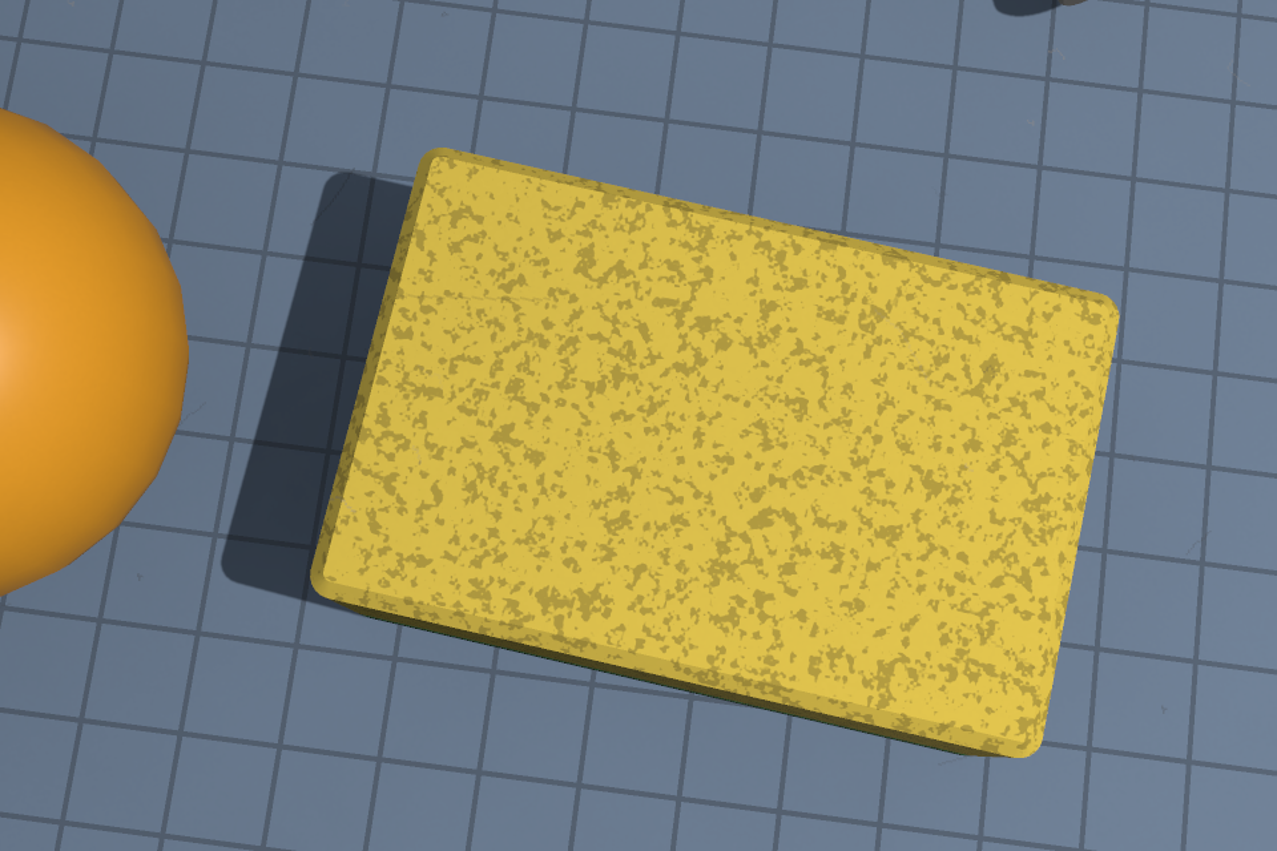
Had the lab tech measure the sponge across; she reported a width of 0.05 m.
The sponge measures 0.05 m across.
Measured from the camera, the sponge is 0.175 m away.
